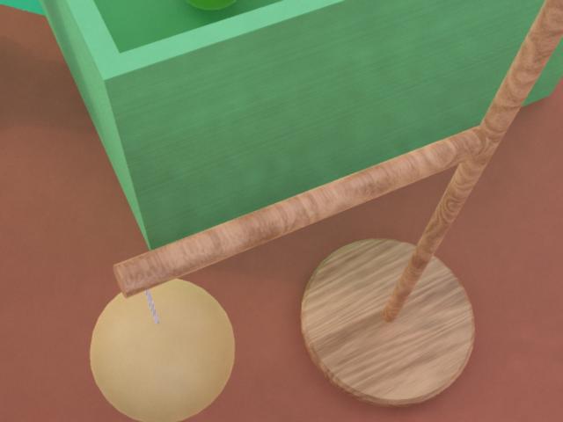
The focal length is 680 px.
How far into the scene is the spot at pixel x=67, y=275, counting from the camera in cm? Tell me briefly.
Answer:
I'd say 53.1 cm.
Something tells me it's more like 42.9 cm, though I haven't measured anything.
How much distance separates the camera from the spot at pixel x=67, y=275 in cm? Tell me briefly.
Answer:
Close to 53.1 cm.
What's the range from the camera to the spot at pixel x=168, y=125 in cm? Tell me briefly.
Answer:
Its depth is about 40.6 cm.
